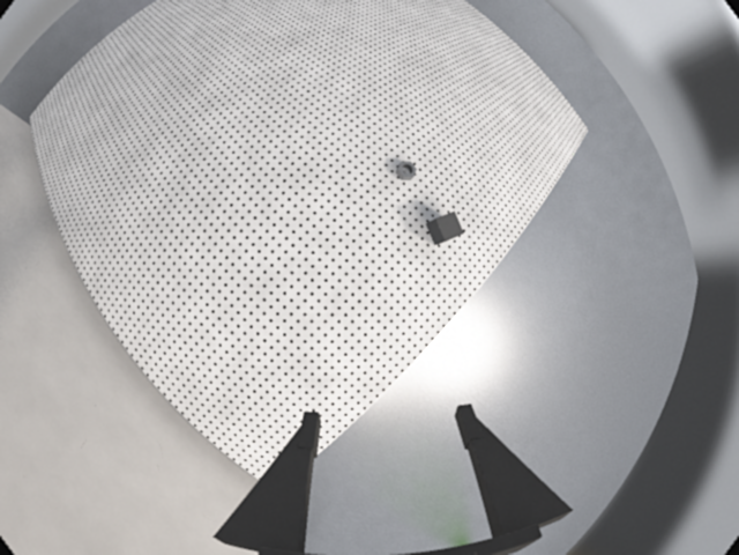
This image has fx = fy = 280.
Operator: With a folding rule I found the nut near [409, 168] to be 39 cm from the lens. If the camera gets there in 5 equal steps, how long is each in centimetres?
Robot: 7.8 cm
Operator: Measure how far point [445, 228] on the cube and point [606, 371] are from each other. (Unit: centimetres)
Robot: about 240.1 cm
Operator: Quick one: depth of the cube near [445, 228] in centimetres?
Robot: about 36.6 cm
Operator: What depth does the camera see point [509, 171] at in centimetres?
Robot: about 43.9 cm
